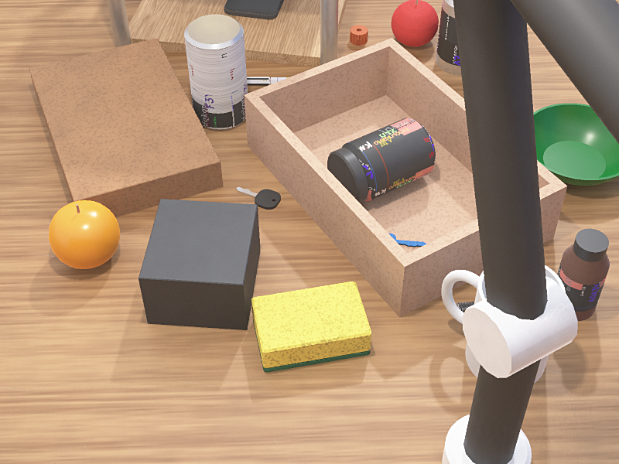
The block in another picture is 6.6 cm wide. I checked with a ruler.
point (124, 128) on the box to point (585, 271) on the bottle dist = 52.2 cm
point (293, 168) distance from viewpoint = 101.1 cm
